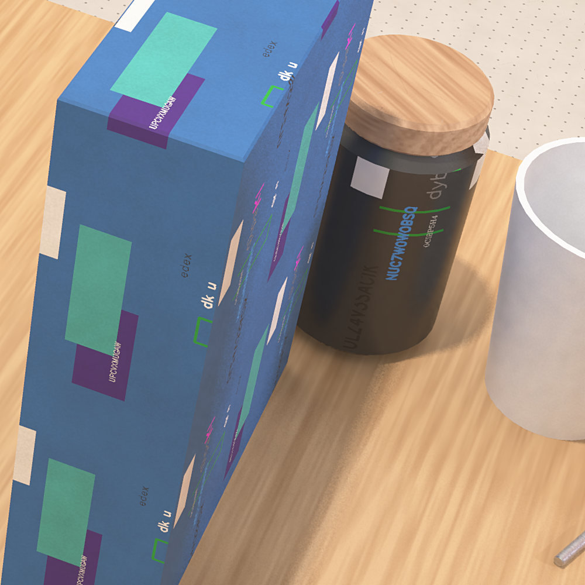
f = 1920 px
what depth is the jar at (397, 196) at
about 72.5 cm
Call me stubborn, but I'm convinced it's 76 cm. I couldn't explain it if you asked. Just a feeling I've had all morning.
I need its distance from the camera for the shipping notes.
about 72.5 cm
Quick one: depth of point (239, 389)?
about 66.3 cm
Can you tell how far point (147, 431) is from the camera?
about 59.2 cm
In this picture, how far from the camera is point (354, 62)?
about 66.9 cm
